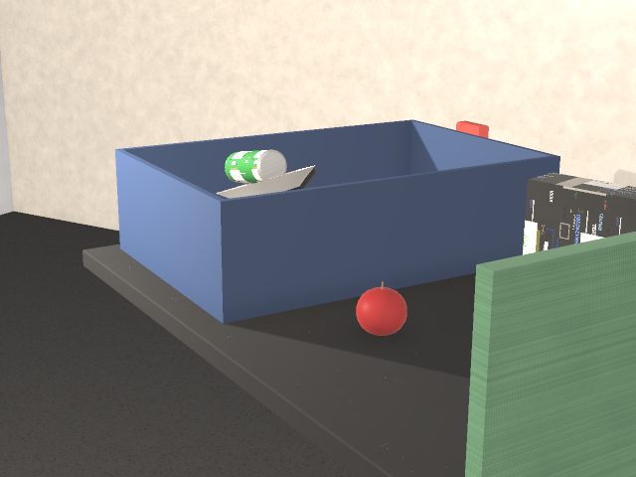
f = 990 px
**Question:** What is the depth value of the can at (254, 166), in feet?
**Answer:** Roughly 5.1 feet.

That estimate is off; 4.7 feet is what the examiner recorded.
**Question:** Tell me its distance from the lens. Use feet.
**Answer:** From what you told me, 4.7 feet.

